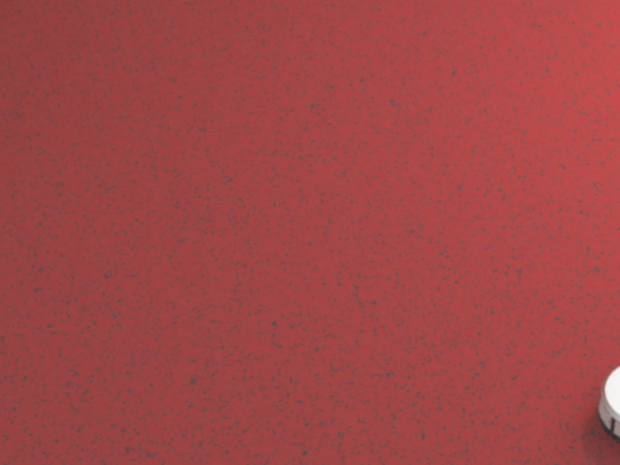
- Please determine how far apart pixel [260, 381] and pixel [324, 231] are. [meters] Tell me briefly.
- 0.22 m or so.
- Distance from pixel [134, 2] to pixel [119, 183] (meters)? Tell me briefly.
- I get 0.35 m.
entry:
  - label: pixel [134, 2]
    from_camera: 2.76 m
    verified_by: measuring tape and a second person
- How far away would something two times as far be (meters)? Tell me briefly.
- It works out to 5.52 m.
